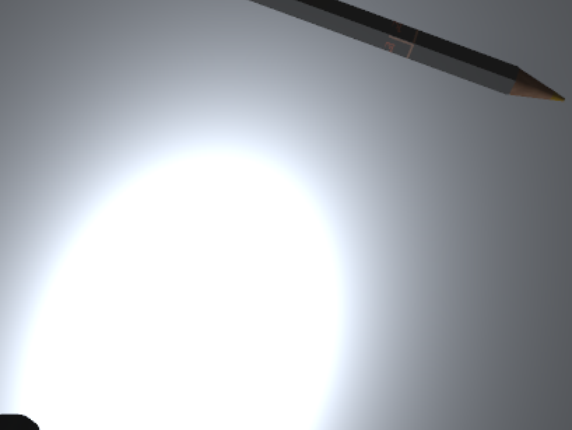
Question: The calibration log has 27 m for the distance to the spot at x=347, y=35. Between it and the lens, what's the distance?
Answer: That 27 m doesn't fit this picture. I'd estimate 26.8 cm.

